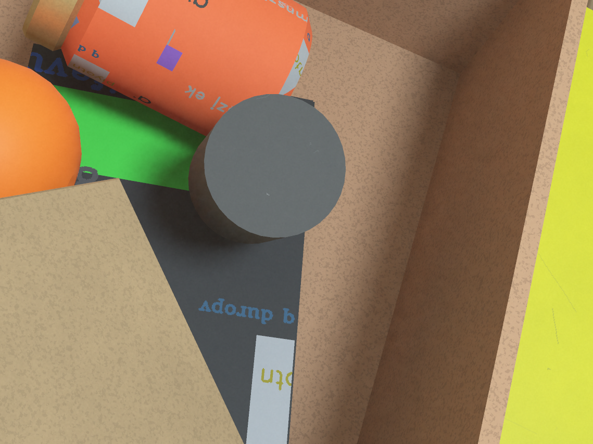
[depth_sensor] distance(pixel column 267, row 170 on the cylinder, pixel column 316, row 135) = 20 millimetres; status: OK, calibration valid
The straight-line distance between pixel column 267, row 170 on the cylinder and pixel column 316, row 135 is 20 millimetres.
